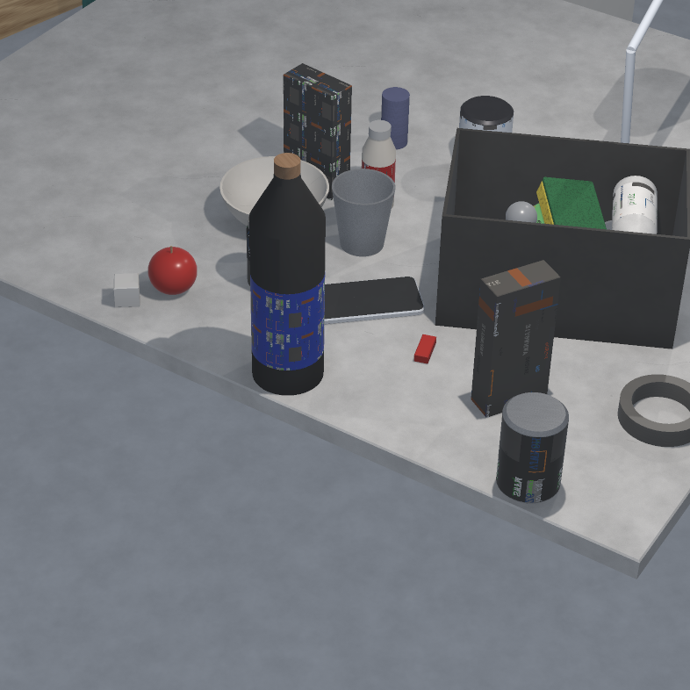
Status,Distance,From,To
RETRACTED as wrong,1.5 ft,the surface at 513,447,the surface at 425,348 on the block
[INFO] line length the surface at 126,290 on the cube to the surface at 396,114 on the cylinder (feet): 1.7
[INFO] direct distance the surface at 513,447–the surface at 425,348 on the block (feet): 0.9
